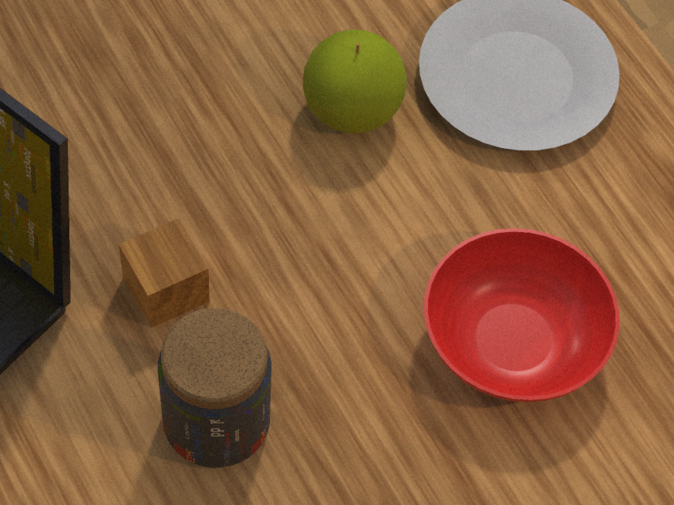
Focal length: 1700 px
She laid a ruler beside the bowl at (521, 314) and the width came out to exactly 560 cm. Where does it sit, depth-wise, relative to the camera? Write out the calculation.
560 cm can't be right, so I'll go by the picture.
Physical span: about 14.5 cm
Opposite edges: (430, 278), (612, 351)
Span in pixels = sqrt((612 - 430)^2 + (351 - 278)^2) = 196 px
Distance = focal length * physical span / span in pixels = 1700 * 14.5 / 196 = 125.8 cm
